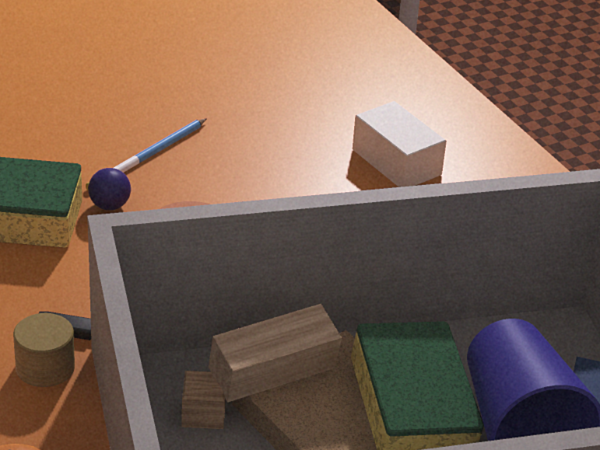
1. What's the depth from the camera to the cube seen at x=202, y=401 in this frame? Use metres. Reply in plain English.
Roughly 1.085 meters.
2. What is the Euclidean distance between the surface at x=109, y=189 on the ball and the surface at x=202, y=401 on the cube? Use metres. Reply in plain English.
I get 0.247 meters.
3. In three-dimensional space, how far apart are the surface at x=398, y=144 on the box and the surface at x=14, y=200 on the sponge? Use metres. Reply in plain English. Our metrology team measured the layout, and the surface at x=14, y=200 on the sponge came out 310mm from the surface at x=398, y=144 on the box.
I'll go with the given 0.31 meters.
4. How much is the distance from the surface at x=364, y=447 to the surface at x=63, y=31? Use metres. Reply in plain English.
Straight line: 0.598 meters.
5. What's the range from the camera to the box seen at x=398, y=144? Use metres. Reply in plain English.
It's 1.321 meters away.
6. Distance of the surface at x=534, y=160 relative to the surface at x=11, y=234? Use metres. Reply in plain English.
Straight line: 0.441 meters.
